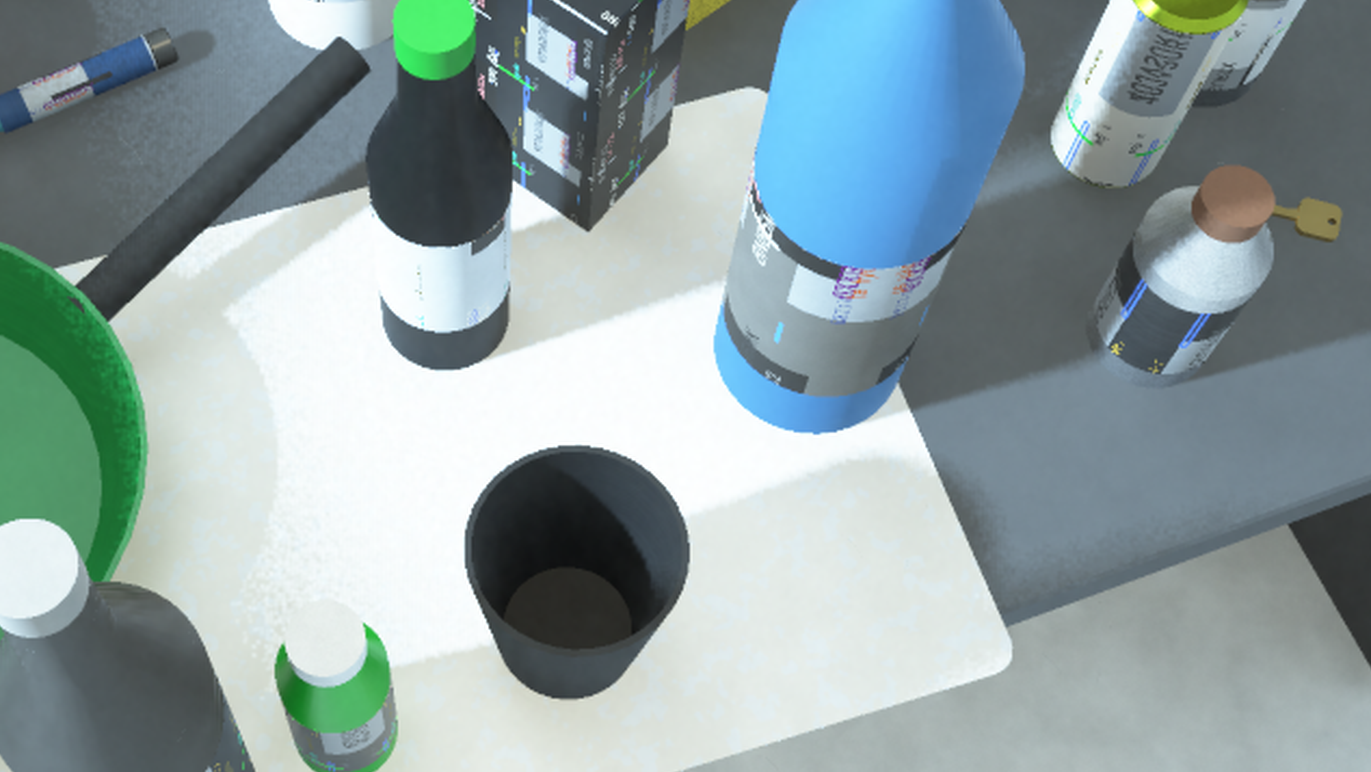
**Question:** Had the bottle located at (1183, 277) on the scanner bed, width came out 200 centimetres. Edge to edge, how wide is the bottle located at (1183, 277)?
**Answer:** 200 centimetres can't be right. It looks like about 5.5 centimetres.

